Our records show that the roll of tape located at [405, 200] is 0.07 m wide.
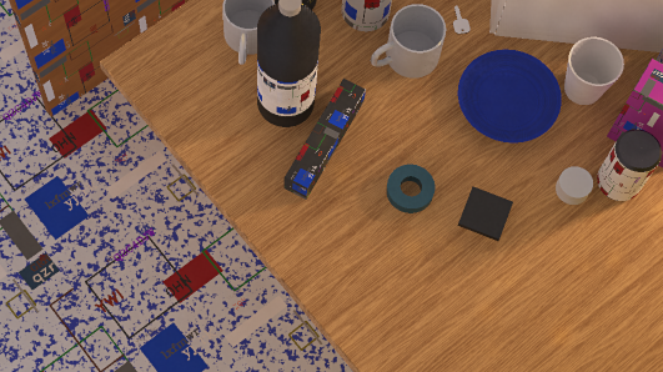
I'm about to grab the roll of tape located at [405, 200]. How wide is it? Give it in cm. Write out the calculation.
True size = 7.0 cm (as stated)
There's nothing to calculate: the width is 7.0 cm.
